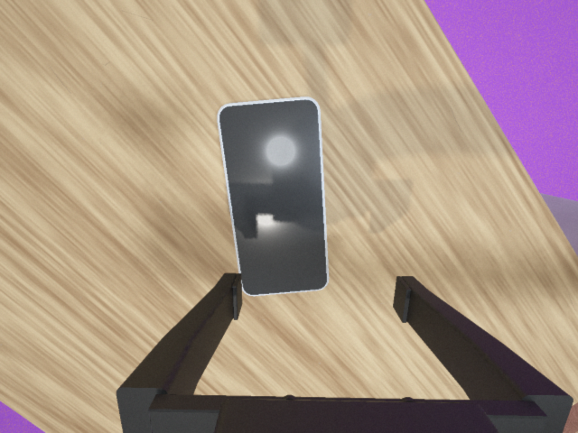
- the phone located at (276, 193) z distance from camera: 23.1 centimetres
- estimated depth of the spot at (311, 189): 23.1 centimetres
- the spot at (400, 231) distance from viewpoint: 25.1 centimetres
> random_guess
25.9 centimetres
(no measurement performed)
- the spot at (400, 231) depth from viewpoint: 25.1 centimetres
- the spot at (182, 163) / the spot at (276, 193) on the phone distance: 7.8 centimetres
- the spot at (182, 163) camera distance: 23.1 centimetres
